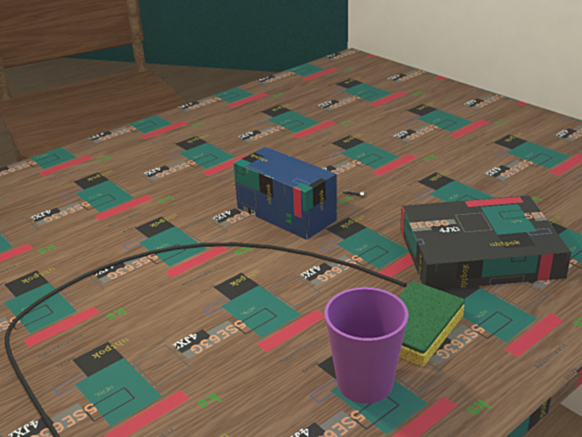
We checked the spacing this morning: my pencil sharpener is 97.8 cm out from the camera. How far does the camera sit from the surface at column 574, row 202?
104.6 cm
